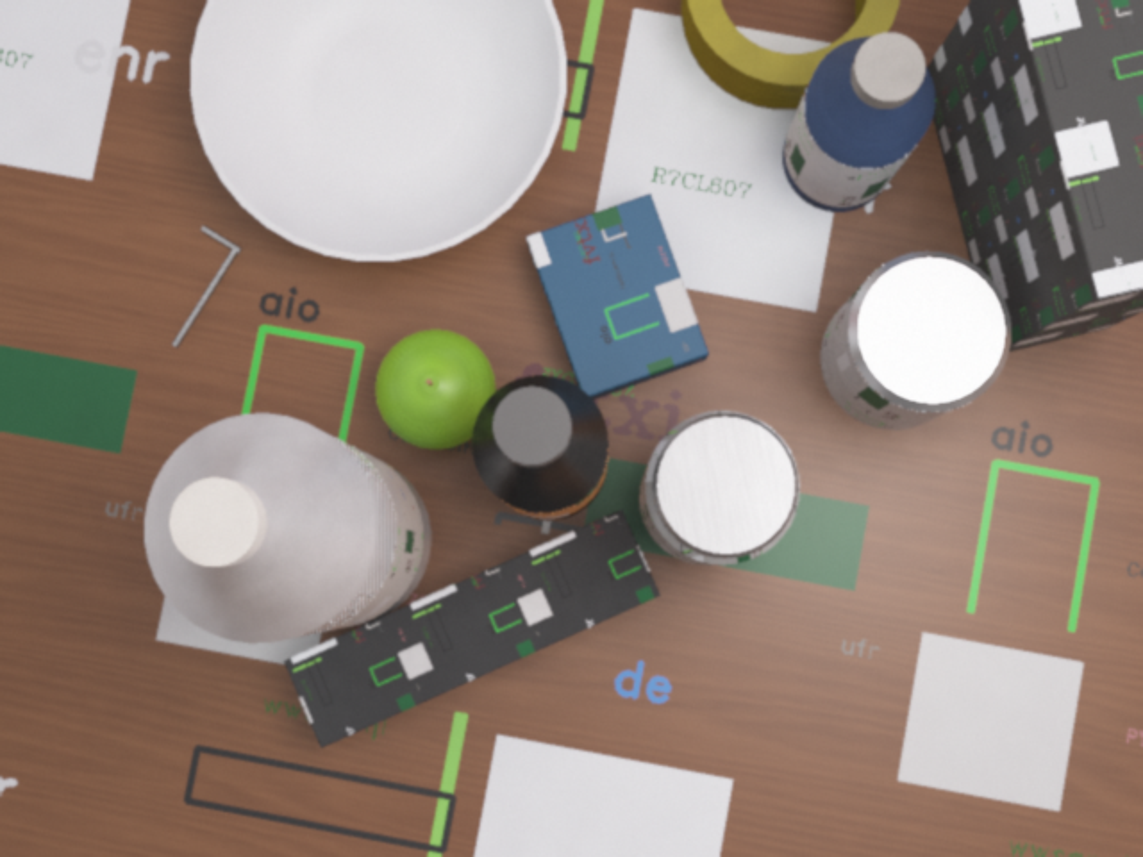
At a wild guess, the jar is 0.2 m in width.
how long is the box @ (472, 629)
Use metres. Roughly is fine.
0.18
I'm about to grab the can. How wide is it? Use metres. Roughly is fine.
0.07
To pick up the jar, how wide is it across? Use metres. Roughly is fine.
0.07
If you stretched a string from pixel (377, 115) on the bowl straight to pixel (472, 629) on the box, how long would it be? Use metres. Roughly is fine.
0.27
